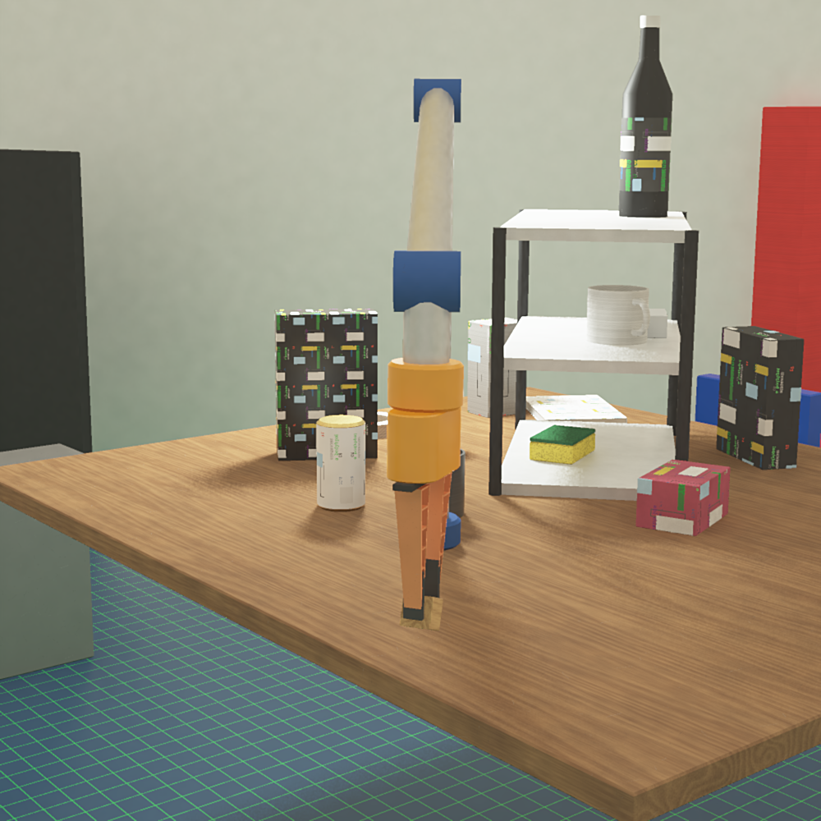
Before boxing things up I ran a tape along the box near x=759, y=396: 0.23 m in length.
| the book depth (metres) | 2.7 |
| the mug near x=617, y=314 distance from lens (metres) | 2.2 |
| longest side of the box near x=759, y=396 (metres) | 0.23 |
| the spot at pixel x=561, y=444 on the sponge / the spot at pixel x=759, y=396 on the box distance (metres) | 0.34 |
